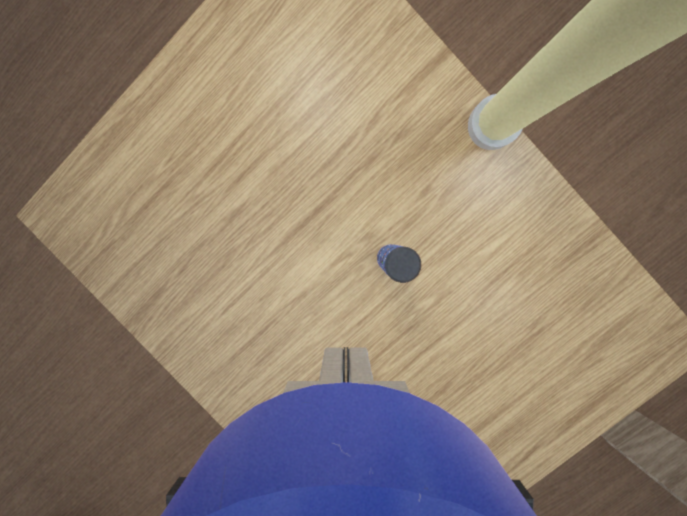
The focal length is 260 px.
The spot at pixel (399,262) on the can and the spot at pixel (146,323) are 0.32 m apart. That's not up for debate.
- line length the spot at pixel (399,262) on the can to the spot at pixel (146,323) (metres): 0.32
